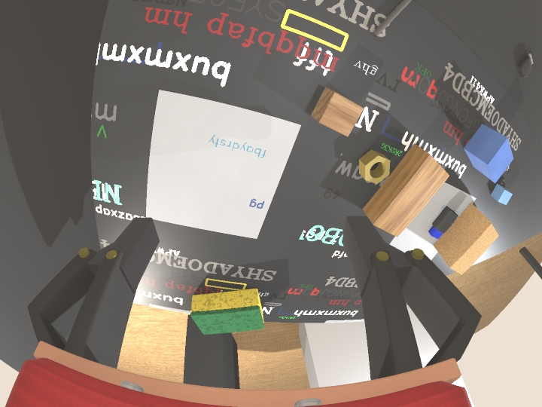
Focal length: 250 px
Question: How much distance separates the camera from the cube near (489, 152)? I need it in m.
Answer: 0.188 m

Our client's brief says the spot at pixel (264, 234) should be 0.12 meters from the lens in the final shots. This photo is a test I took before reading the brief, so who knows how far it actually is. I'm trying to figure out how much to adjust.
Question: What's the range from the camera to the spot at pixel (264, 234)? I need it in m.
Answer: 0.252 m

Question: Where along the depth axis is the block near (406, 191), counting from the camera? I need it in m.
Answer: 0.211 m

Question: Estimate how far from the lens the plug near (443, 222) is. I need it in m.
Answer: 0.264 m

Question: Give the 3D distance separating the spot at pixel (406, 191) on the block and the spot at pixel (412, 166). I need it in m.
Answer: 0.024 m

